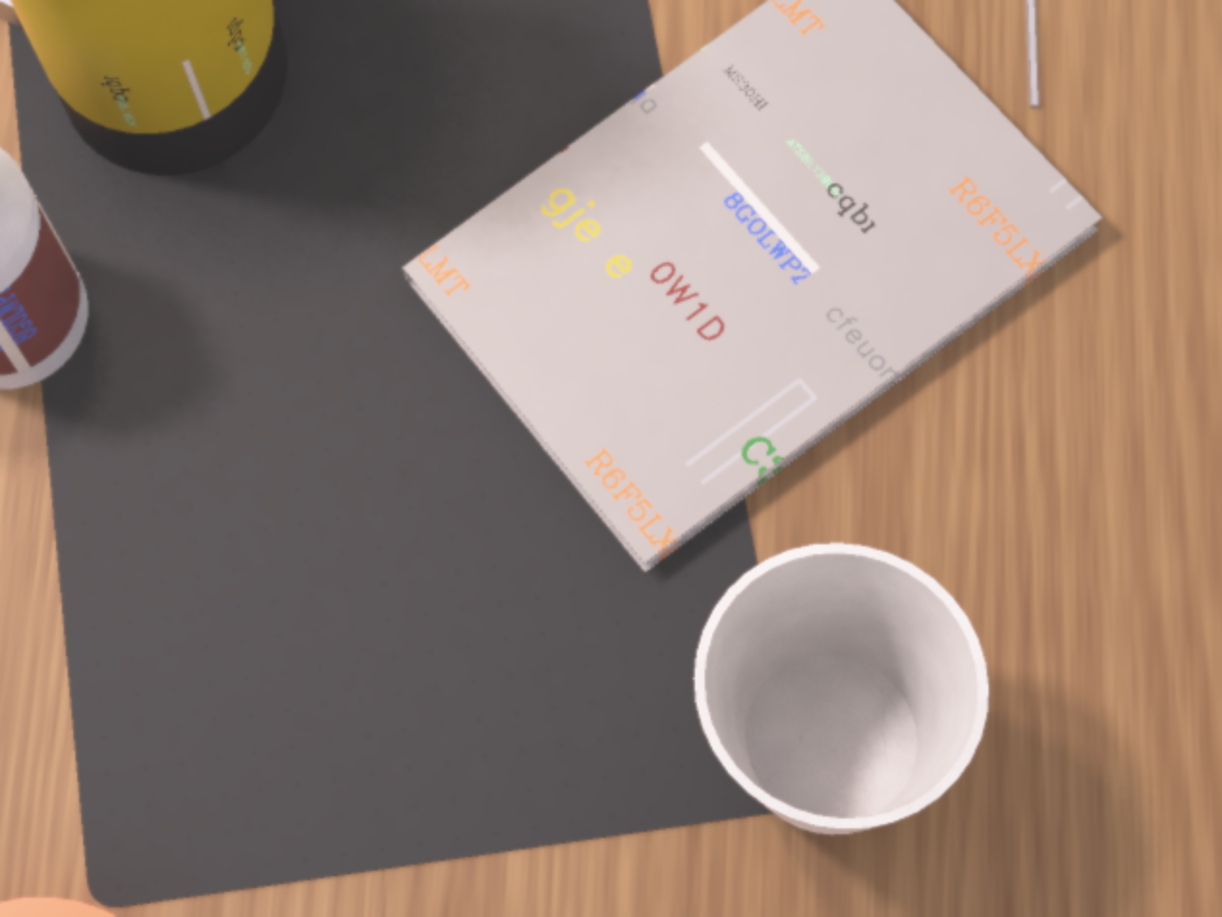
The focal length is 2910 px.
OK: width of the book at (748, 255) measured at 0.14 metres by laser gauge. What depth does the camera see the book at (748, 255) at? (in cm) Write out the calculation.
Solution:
True size ≈ 14.0 cm (your figure)
Edges: (637, 94), (869, 401)
Size in pixels = √((869 - 637)² + (401 - 94)²) = 385 px
Distance from the camera = focal length × true size / size in pixels = 2910 × 14.0 / 385 = 105.8 cm
